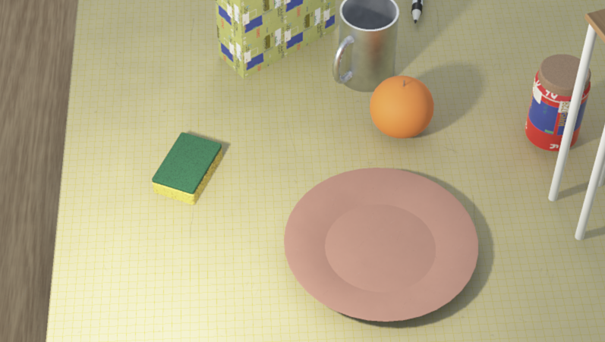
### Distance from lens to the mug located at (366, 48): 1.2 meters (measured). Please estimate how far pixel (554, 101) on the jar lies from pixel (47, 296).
0.88 meters.

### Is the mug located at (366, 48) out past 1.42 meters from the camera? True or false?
False.

